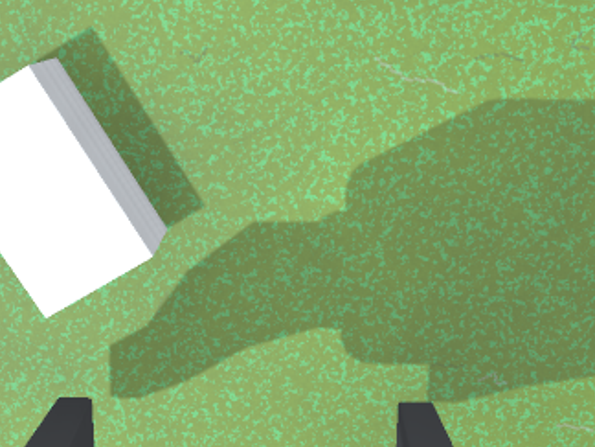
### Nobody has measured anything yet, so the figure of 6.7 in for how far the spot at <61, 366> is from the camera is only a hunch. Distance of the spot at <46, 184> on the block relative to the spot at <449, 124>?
~3.3 in

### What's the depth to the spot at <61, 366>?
~7.4 in

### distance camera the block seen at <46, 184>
~6.1 in

